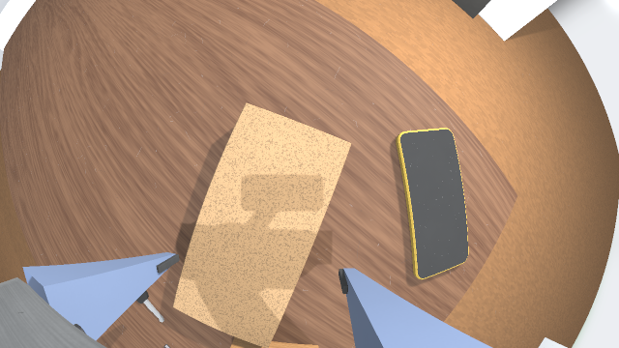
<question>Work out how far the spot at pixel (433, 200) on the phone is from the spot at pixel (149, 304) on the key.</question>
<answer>I'd say 33.8 cm.</answer>
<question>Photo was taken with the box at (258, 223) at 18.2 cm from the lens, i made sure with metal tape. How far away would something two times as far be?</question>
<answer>Going by the figure you gave, it's 36.4 cm.</answer>
